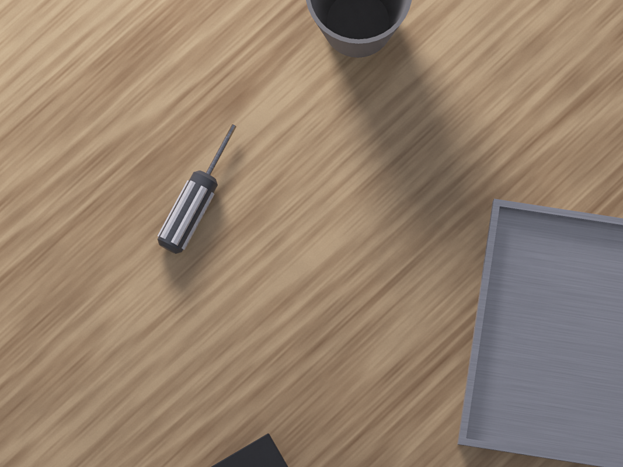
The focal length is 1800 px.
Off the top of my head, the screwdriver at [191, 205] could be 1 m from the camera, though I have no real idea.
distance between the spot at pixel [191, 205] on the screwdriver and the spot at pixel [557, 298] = 0.3 m
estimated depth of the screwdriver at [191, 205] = 1.3 m
